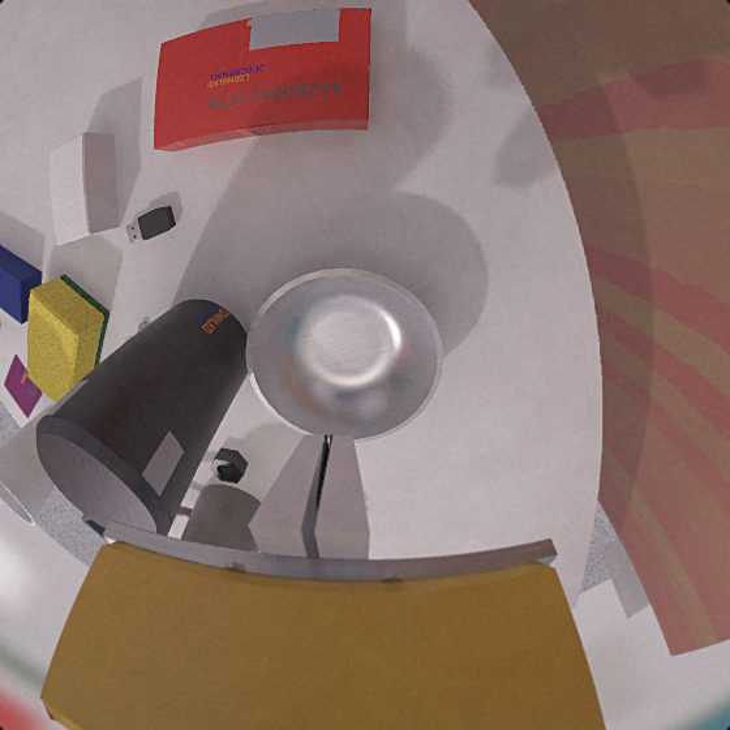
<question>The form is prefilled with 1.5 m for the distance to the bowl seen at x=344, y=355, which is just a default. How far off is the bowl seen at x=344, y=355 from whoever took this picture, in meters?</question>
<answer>0.186 m</answer>
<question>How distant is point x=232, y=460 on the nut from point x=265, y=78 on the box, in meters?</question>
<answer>0.242 m</answer>
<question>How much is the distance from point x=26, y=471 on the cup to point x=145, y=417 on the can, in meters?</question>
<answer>0.194 m</answer>
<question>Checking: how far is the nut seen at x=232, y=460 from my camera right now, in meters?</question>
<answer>0.22 m</answer>
